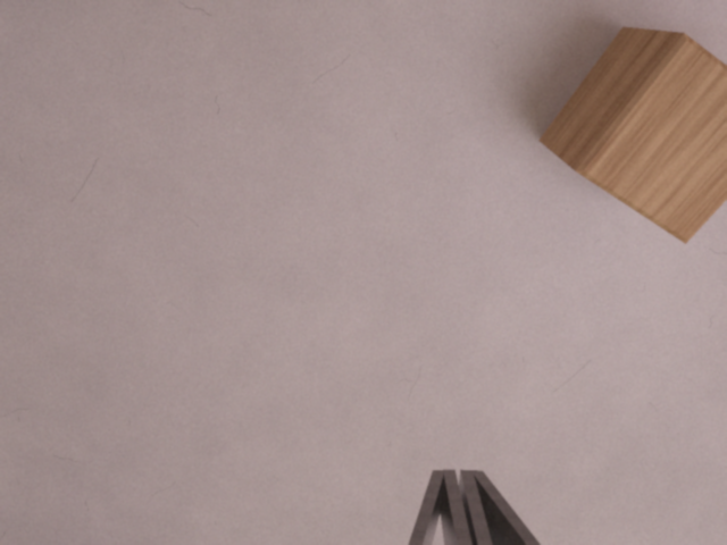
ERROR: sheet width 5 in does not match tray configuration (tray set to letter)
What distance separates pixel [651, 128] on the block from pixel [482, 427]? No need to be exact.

around 6 in

